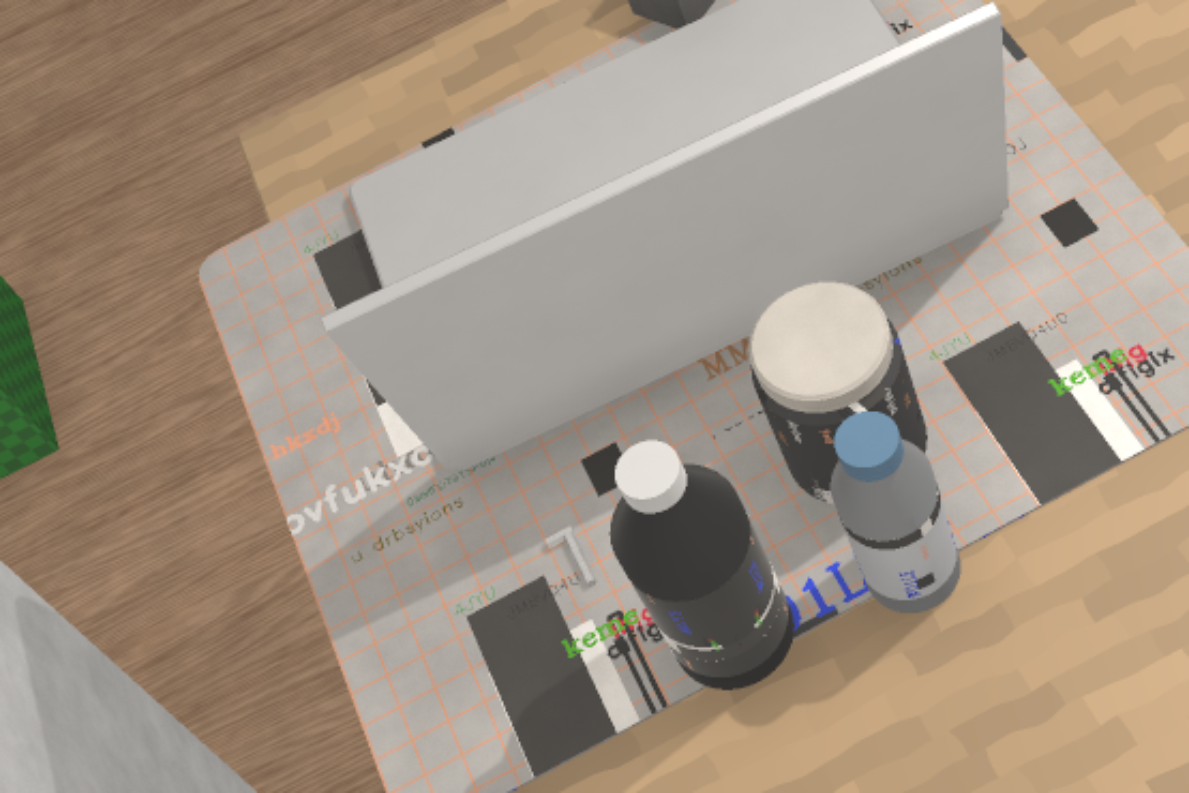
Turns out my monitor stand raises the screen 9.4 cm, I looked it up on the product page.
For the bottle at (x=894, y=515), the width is 4.7 cm.
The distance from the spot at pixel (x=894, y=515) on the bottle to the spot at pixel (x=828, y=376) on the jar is 7.9 cm.
